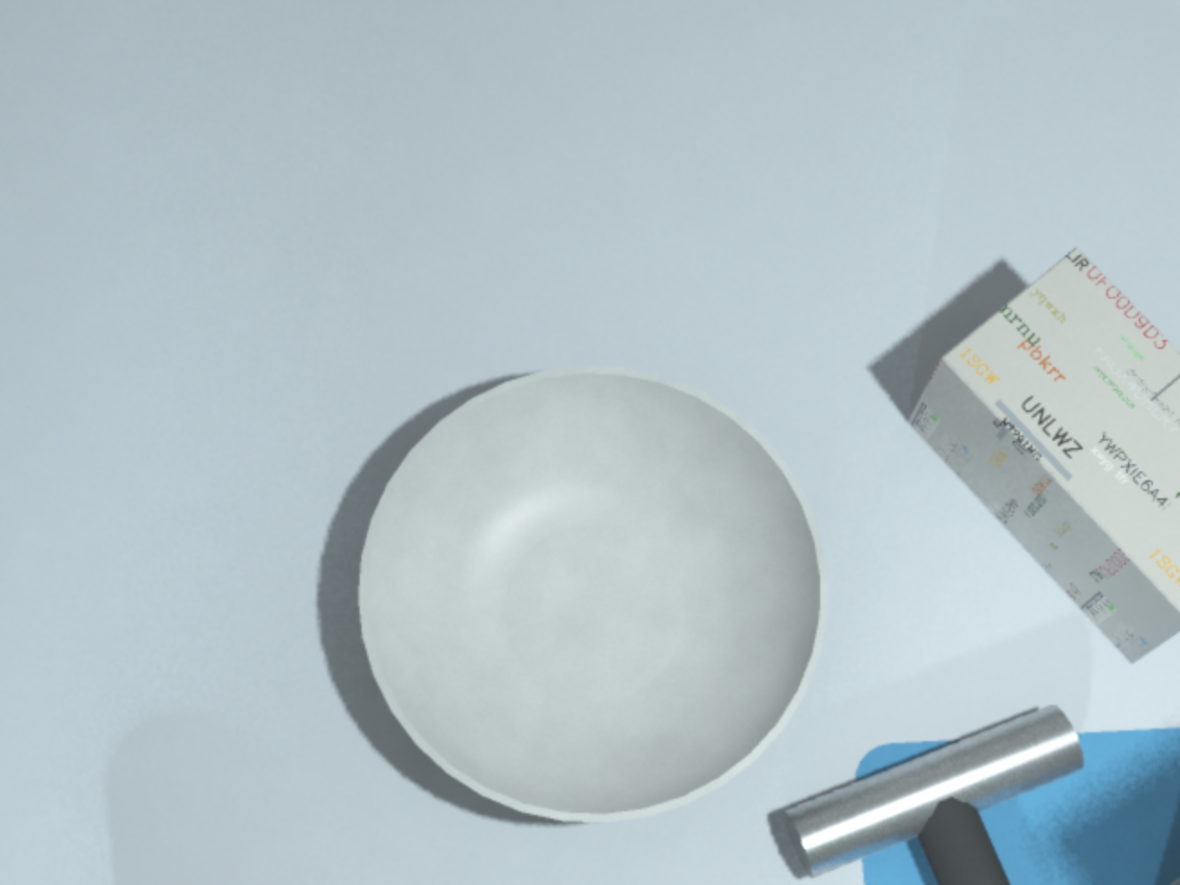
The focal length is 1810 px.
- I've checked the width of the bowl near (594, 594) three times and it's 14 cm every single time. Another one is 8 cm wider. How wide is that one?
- 22 cm
